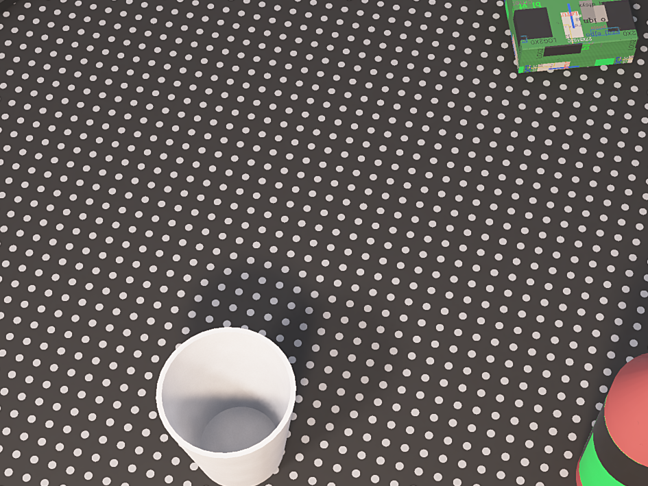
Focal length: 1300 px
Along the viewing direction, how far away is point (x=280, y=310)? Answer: 0.875 meters
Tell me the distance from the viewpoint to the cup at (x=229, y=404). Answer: 0.834 meters
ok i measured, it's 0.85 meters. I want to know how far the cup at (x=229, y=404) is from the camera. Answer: 0.85 meters
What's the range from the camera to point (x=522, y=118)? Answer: 0.959 meters
